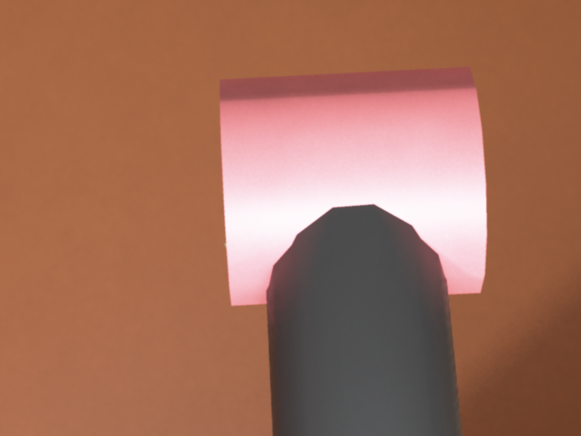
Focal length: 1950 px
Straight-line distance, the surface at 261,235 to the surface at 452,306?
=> 1.276 m
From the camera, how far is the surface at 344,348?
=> 0.587 m
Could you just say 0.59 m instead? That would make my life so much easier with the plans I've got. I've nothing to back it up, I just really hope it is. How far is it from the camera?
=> 0.587 m
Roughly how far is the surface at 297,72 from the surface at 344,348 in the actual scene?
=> 1.343 m
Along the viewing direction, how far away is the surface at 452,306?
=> 1.876 m
